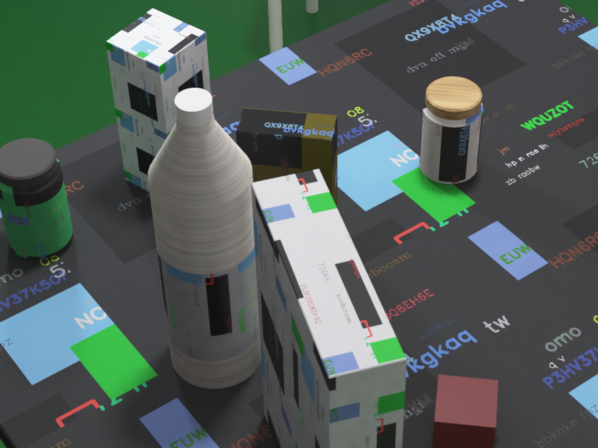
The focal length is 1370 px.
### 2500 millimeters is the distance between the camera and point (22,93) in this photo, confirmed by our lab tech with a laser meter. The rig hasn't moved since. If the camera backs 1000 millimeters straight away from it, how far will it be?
It works out to 3500 millimeters.

